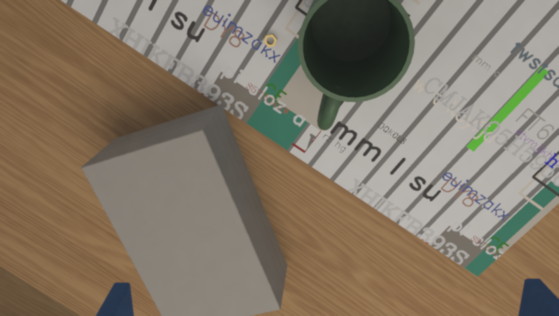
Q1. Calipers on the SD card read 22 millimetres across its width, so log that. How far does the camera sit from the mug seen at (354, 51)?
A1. About 393 millimetres from the camera.

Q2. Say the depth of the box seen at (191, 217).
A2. Close to 398 millimetres.

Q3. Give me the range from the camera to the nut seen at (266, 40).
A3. Roughly 397 millimetres from the viewpoint.

